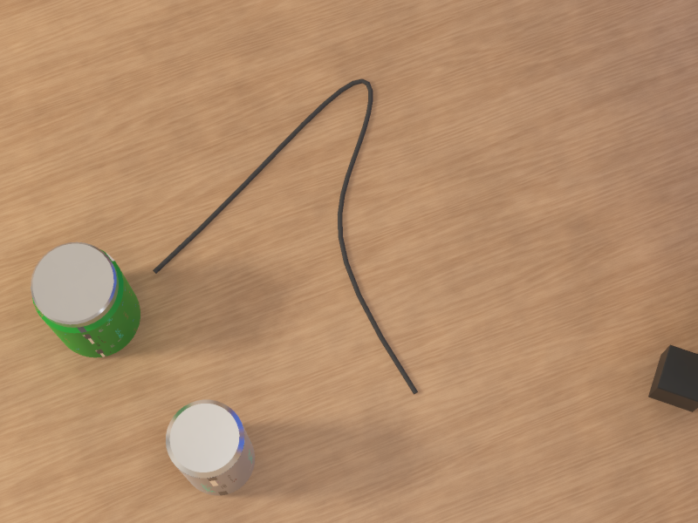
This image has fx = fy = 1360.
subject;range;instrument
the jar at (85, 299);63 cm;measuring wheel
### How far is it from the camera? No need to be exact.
63 cm

